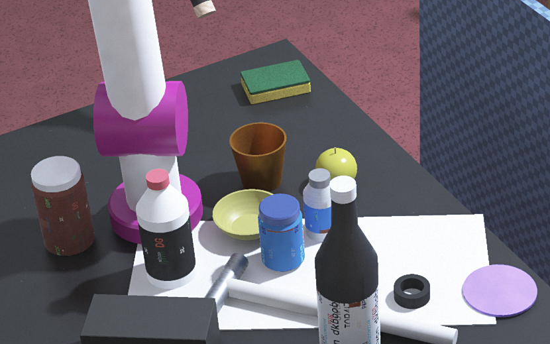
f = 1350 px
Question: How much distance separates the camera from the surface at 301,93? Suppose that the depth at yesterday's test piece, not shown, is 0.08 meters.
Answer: 2.21 meters.

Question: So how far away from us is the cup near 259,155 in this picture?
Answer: 1.96 meters.

